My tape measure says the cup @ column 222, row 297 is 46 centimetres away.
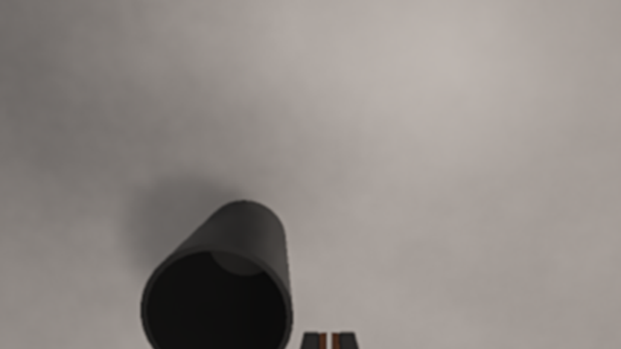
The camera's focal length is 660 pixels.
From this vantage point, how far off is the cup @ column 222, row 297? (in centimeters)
46

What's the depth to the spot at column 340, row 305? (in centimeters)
50

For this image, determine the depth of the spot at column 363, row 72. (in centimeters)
46

